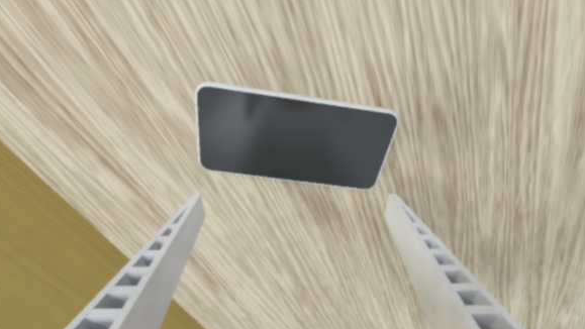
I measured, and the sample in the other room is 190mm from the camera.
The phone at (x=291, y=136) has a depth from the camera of 209mm.
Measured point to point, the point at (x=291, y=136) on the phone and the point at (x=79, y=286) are 552mm apart.
